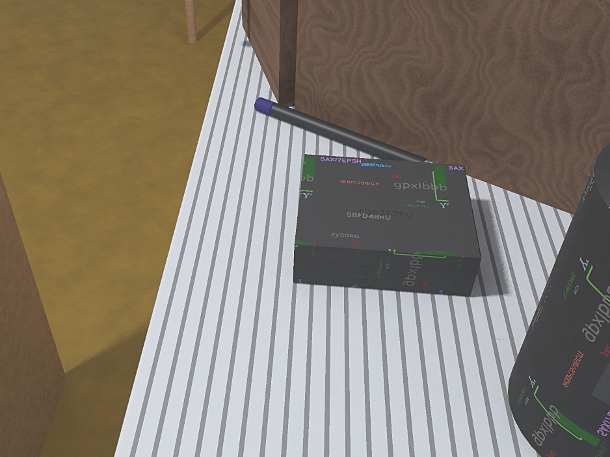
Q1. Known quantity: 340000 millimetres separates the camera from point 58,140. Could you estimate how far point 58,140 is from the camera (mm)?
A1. 340000 millimetres can't be right. It looks like about 1662 millimetres.

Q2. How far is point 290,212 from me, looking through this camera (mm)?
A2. Roughly 384 millimetres.

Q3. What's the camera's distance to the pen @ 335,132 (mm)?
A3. Roughly 429 millimetres.

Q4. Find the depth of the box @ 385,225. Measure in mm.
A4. Roughly 336 millimetres.

